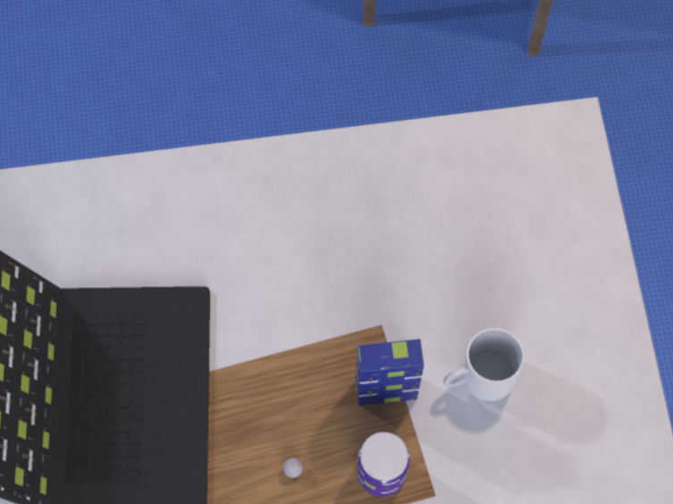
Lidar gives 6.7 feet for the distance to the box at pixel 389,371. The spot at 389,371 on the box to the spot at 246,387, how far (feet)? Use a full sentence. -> The direct distance between the spot at 389,371 on the box and the spot at 246,387 works out to 0.9 feet.
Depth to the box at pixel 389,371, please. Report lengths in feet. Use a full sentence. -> The scene depth at the box at pixel 389,371 is 6.7 feet.
